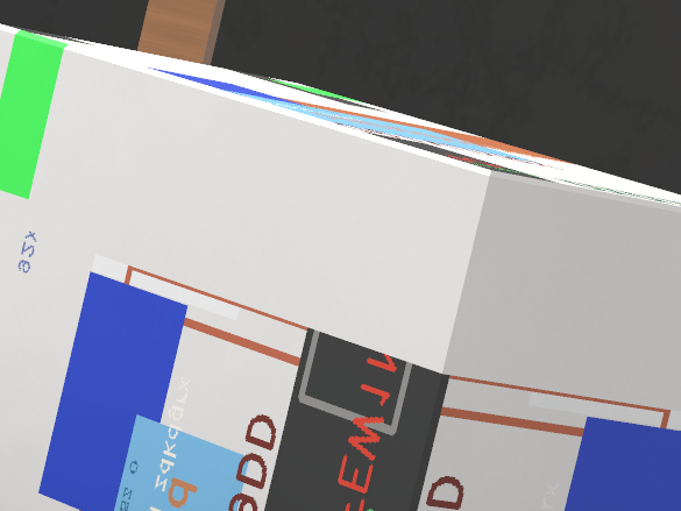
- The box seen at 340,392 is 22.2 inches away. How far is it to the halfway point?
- 11.1 inches
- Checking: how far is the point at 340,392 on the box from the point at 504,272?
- 0.9 inches
